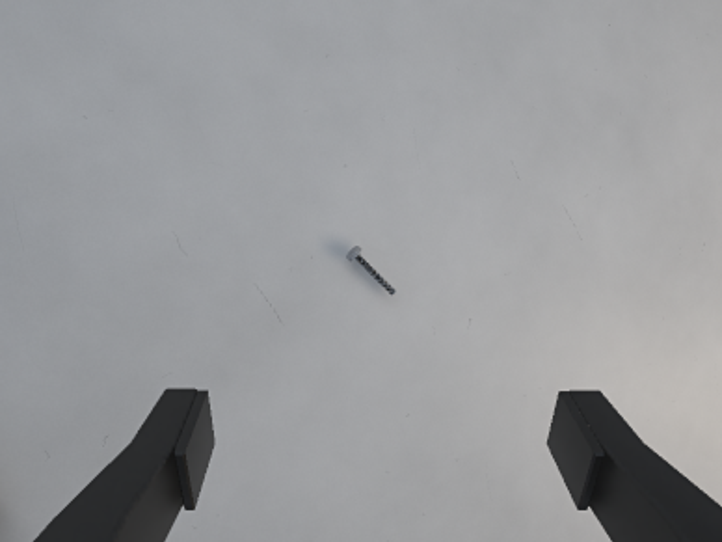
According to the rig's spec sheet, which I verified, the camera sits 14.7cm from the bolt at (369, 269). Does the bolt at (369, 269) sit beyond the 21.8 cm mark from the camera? no
